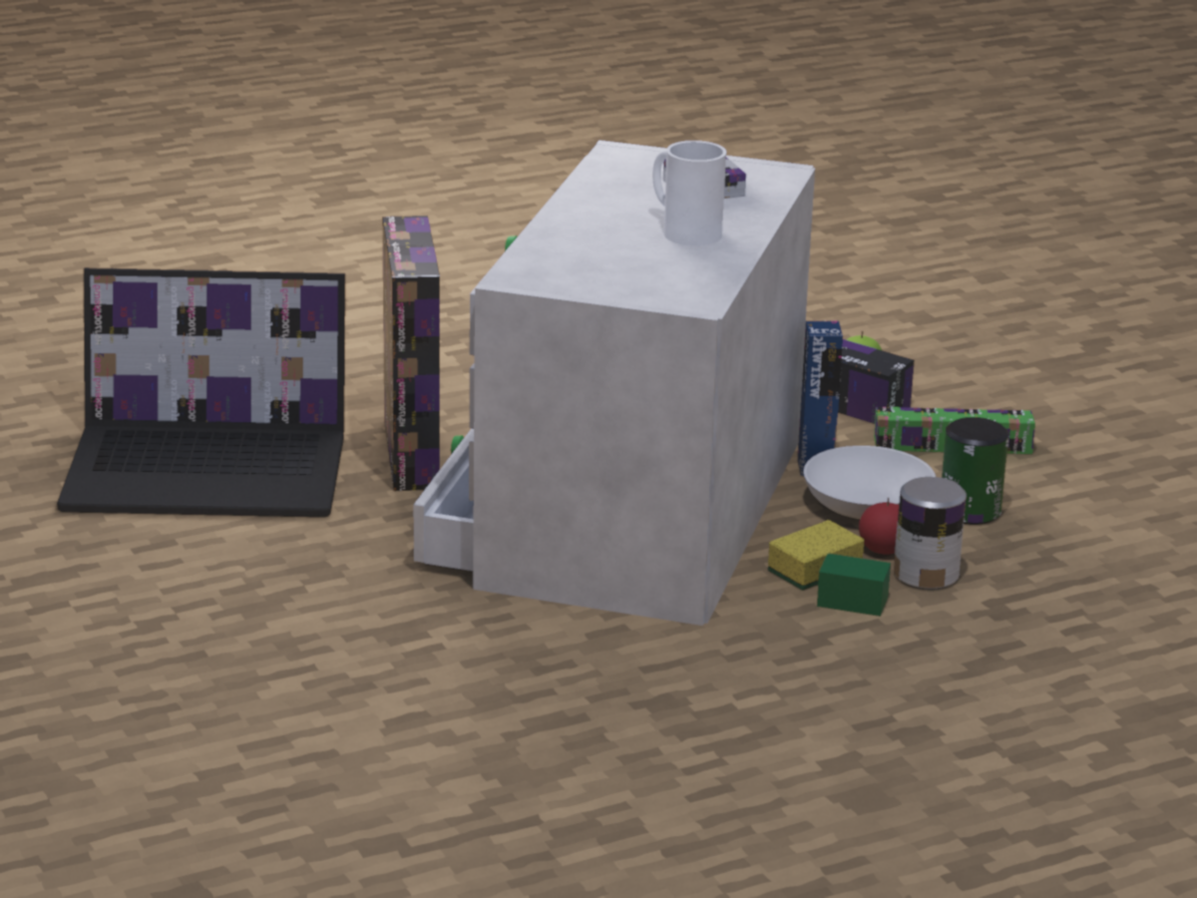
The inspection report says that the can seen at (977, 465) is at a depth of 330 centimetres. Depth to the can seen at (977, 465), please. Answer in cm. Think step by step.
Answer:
Depth: about 330.0 cm, as given
There's nothing to calculate: the depth is 330.0 cm.
